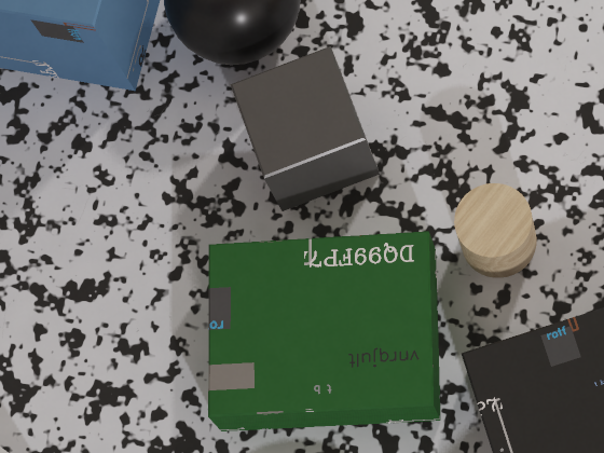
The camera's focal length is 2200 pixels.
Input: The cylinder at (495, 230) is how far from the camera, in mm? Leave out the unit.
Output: 863
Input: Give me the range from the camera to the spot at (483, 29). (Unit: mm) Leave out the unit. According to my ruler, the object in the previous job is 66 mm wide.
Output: 921
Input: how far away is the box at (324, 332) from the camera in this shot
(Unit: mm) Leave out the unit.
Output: 863
